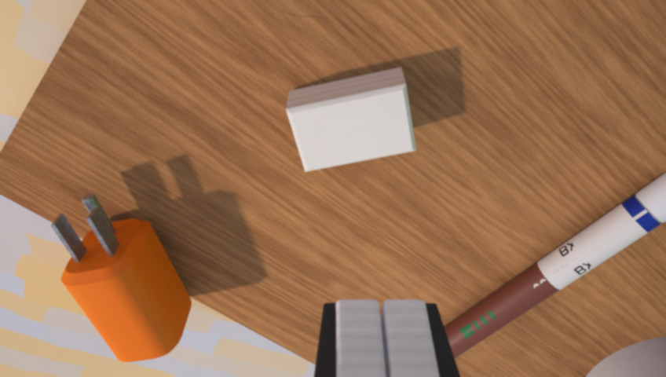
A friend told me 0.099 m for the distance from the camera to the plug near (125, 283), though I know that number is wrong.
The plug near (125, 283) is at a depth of 0.171 m.
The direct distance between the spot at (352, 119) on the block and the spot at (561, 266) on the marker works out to 0.104 m.
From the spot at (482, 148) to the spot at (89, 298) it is 0.145 m.
